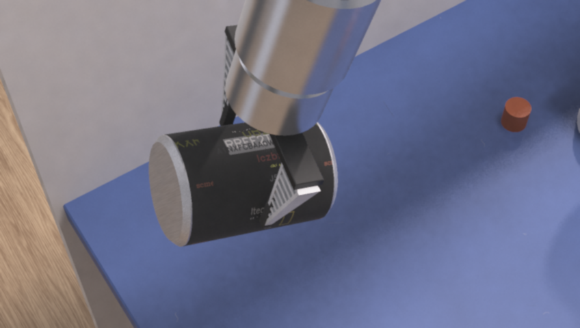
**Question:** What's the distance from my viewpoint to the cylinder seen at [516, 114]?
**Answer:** 104.1 centimeters.

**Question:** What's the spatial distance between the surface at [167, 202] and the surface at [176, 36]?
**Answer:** 31.6 centimeters.

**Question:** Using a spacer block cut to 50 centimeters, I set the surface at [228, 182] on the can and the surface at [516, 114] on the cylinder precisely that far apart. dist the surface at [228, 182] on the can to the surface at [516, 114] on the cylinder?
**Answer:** 50 centimeters.

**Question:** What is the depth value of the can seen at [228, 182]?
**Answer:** 61.6 centimeters.

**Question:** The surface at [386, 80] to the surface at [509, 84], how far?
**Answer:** 13.5 centimeters.

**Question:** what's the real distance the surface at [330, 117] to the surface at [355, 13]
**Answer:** 56.8 centimeters.

